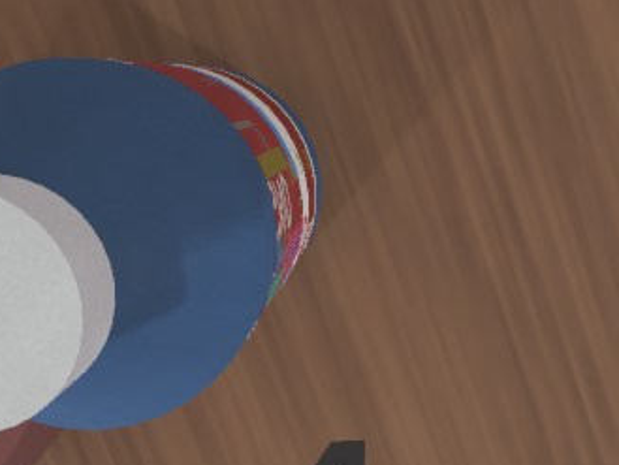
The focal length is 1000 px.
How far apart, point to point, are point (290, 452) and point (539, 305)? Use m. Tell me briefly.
0.078 metres or so.

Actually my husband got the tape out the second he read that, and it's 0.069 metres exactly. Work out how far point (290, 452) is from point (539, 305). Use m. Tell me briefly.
Based on your figure, 0.069 metres.

